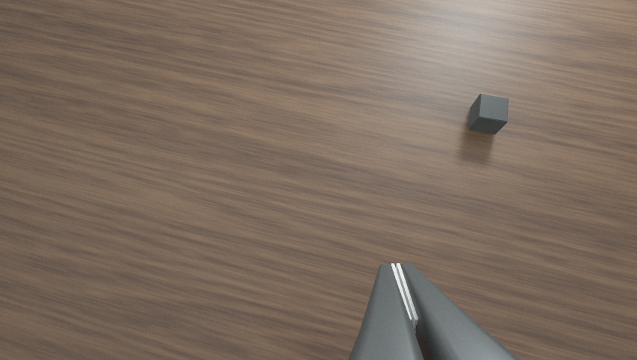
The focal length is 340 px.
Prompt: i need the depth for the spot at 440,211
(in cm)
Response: approximately 26.5 centimeters

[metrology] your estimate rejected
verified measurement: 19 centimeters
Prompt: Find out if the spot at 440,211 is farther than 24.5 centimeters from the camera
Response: no

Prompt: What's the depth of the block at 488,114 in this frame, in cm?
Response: approximately 19.1 centimeters

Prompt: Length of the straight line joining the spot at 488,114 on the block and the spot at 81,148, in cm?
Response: approximately 24.6 centimeters

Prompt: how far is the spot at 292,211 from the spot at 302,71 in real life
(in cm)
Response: approximately 9.5 centimeters

